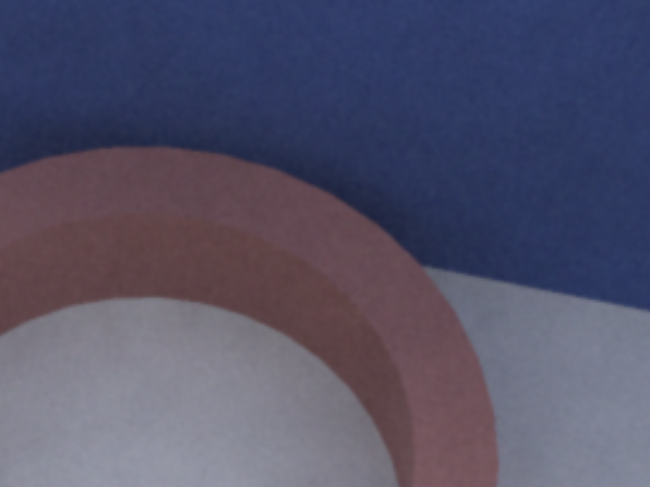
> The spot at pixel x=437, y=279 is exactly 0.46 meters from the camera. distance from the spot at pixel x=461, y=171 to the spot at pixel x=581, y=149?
0.02 meters
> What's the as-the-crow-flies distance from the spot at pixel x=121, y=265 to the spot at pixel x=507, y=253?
0.058 meters
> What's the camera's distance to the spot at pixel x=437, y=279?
0.46 meters
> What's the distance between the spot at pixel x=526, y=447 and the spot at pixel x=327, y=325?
0.035 meters
